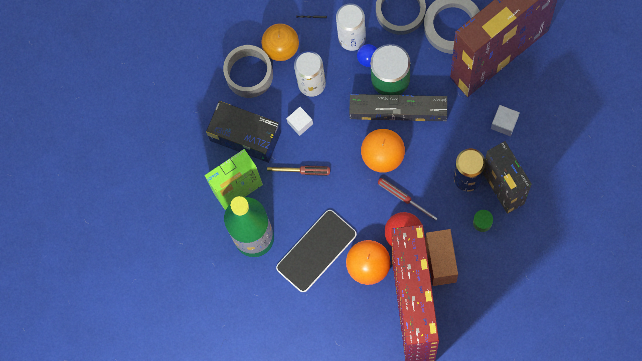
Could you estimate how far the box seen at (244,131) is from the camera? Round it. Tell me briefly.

About 3.1 metres.

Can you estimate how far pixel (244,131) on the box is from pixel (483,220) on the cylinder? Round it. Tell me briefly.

~0.5 metres

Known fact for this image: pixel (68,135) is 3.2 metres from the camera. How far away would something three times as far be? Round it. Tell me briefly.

It works out to 9.6 metres.

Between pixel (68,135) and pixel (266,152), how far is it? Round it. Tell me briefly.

0.4 metres

